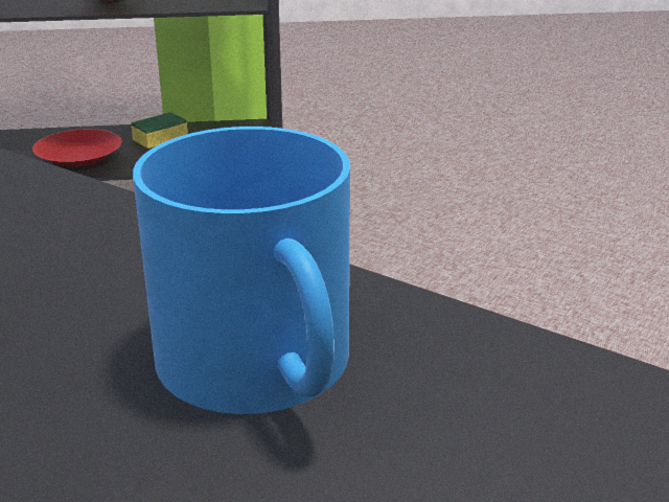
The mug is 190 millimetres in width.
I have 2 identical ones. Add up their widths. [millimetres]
380 millimetres

